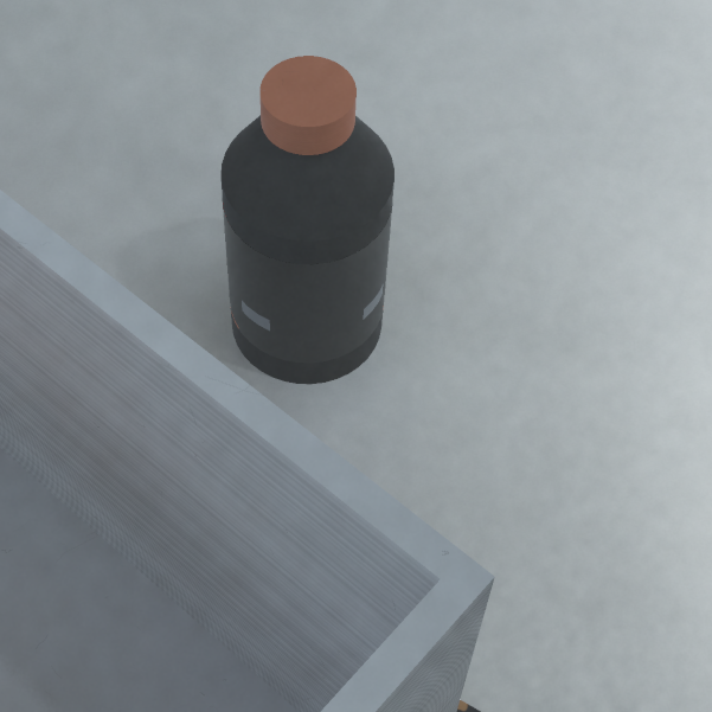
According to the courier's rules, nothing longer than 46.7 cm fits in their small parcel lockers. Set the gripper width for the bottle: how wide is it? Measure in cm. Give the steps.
Distance from the camera ≈ 46.4 cm
Edges: (224, 219), (390, 219)
Span in the image = 390 - 224 = 166 px
Focal length ≈ 1400 px
Actual span = distance from the camera · span in the image / focal length = 46.4 · 166 / 1400 = 5.5 cm
